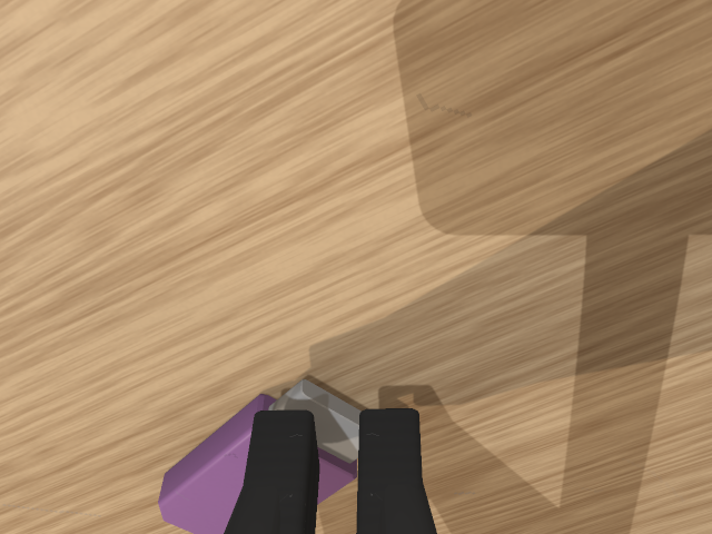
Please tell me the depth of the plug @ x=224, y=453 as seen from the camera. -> 14.7 cm.
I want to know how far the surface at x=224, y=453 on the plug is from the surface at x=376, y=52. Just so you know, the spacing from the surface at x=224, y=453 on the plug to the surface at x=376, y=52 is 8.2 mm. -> I think there's been a mix-up: it looks like 8.2 cm, not 8.2 mm.
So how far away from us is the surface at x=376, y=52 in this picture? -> 10.5 cm or so.
